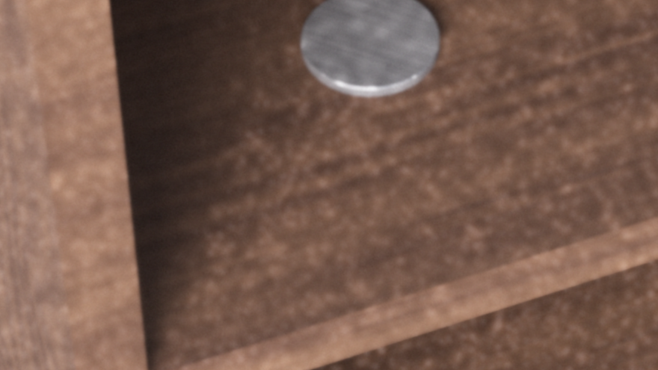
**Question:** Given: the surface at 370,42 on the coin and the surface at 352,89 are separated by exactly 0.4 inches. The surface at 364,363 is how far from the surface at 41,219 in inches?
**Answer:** 7.6 inches

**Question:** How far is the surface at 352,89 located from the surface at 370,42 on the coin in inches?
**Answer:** 0.4 inches

